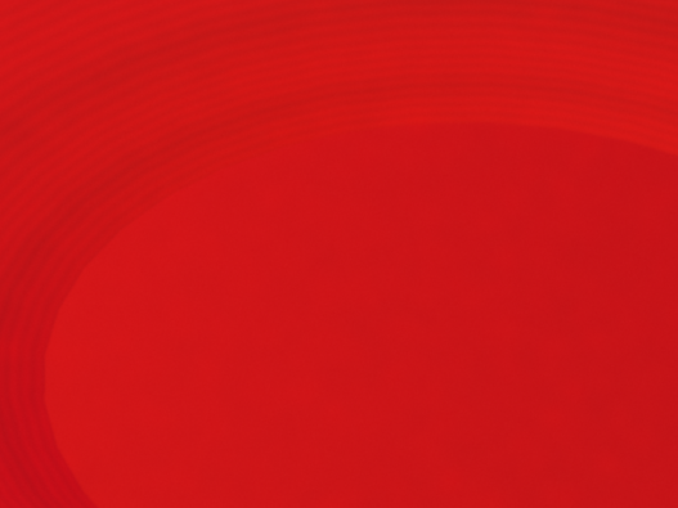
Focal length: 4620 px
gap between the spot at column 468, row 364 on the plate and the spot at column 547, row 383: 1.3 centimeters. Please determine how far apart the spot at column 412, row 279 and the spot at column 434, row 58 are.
5.8 centimeters
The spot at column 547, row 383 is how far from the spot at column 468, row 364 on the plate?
1.3 centimeters
